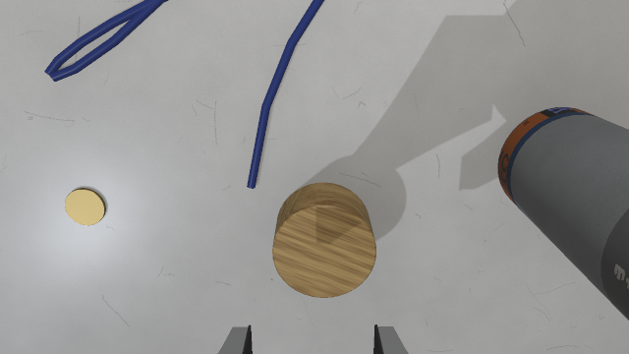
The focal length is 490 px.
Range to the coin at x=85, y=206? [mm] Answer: Approximately 245 mm
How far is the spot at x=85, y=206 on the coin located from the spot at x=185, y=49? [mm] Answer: Approximately 95 mm
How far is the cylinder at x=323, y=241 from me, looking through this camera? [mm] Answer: Approximately 221 mm
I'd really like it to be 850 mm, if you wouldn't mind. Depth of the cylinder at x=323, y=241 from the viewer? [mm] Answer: Approximately 221 mm
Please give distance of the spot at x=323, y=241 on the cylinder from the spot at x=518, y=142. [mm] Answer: Approximately 98 mm
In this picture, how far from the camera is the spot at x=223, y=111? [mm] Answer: Approximately 230 mm
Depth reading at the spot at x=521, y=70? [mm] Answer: Approximately 224 mm
